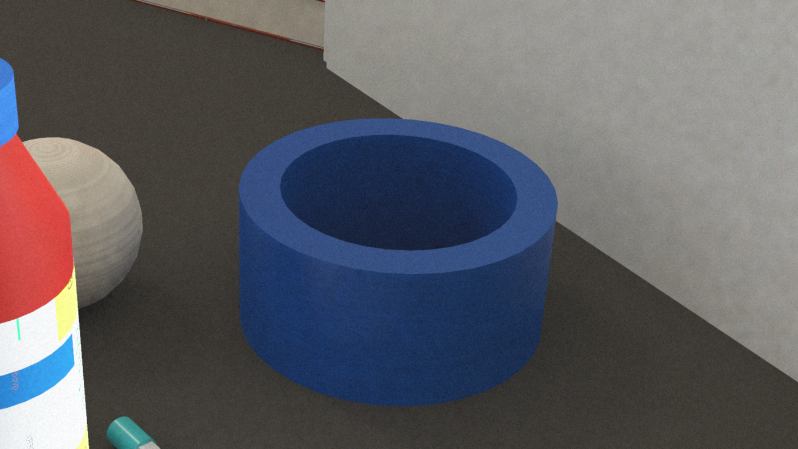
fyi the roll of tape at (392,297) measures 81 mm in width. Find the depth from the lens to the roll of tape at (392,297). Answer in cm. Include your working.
Physical span = 8.1 cm (from the question)
Edge pixels: (239, 254), (548, 270)
Apparent span = sqrt((548 - 239)^2 + (270 - 254)^2) = 309 px
Focal length ≈ 1340 px
Depth = focal length * physical span / apparent span = 1340 * 8.1 / 309 = 35.1 cm
